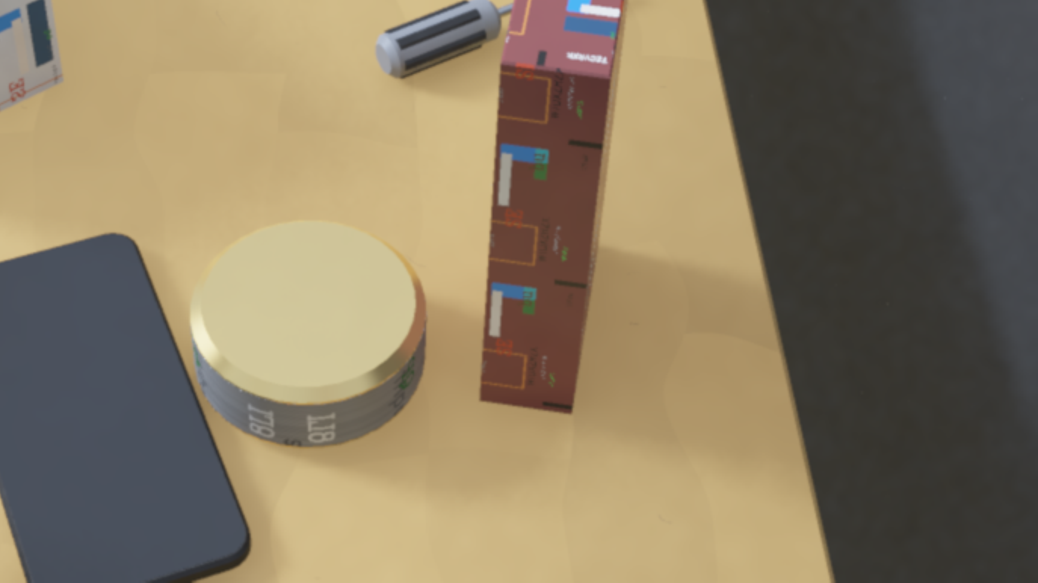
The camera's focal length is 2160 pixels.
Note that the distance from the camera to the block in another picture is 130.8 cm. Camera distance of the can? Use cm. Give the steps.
True size ~ 8.3 cm
Edge pixels: (192, 334), (425, 334)
Size in the image = 425 - 192 = 233 px
Distance = focal length * true size / size in the image = 2160 * 8.3 / 233 = 76.9 cm
